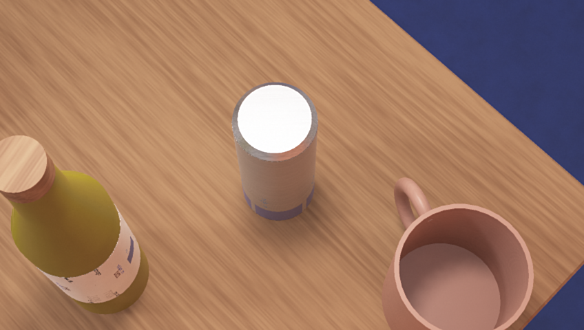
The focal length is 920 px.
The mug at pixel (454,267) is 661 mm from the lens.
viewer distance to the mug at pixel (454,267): 661 mm
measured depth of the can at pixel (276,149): 554 mm
